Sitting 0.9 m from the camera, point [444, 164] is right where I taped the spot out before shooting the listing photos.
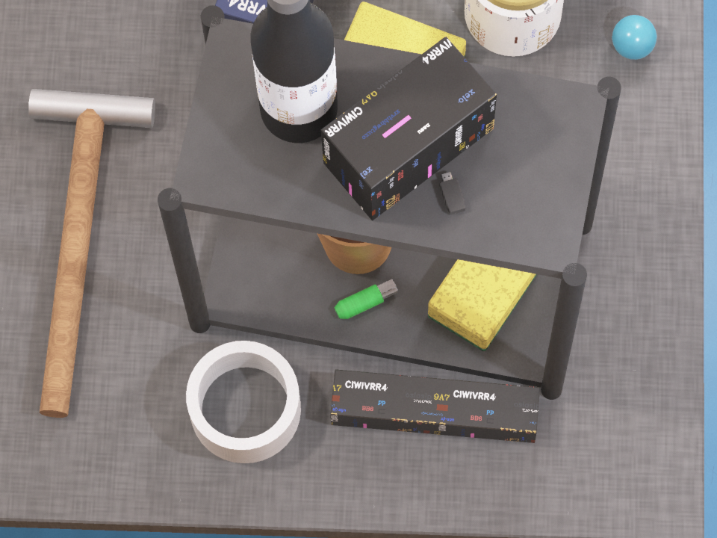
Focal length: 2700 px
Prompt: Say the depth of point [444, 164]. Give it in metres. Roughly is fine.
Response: 0.9 m.

